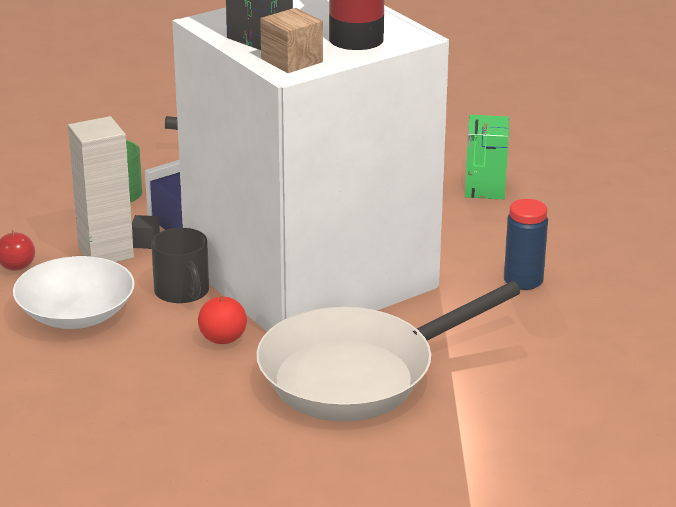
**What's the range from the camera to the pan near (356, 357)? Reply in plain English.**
The pan near (356, 357) has a depth from the camera of 2.35 m.

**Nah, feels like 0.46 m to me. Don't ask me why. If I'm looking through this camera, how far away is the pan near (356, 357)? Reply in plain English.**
The z-distance from the camera to the pan near (356, 357) is 2.35 m.

